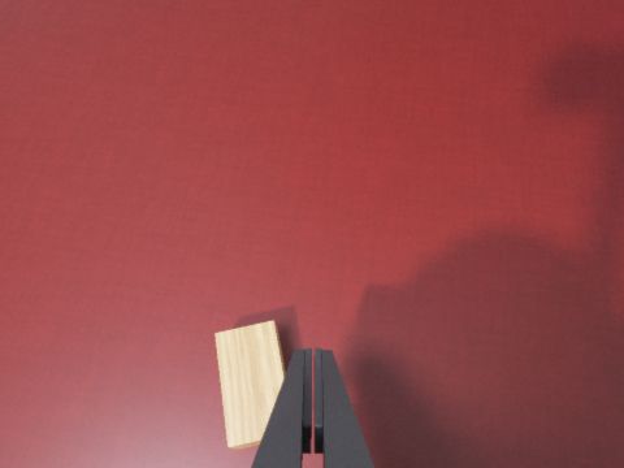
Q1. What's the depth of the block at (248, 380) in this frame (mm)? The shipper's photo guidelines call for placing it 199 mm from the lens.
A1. 175 mm

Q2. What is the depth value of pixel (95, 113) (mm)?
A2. 260 mm

